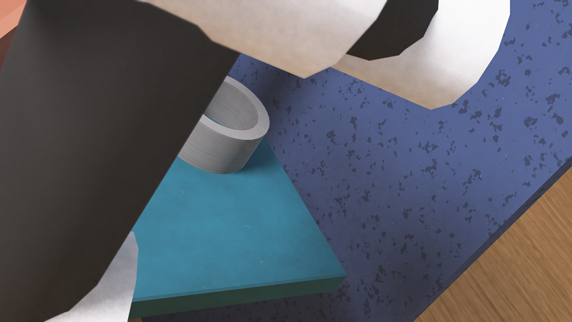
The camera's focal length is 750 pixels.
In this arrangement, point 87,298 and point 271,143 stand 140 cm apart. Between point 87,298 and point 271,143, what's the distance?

140 cm

